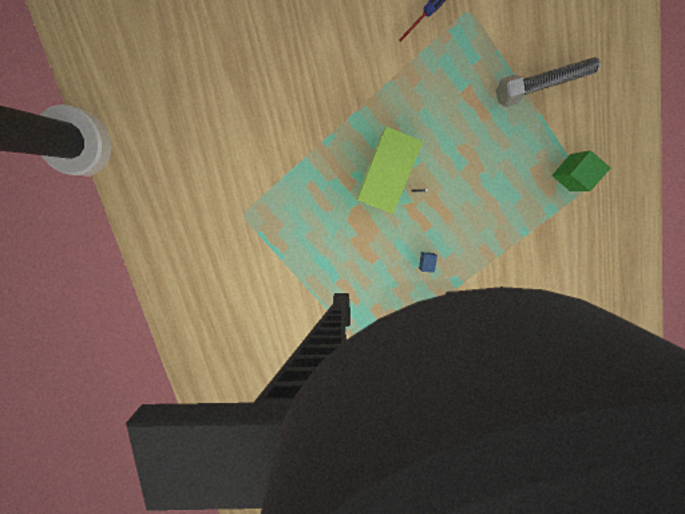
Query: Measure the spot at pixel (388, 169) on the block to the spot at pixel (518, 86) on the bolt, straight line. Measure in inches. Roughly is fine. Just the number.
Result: 8
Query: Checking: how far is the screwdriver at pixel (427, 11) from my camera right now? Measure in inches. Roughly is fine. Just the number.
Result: 15
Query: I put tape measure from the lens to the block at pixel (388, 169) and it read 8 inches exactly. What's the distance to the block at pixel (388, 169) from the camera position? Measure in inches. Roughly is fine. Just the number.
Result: 8
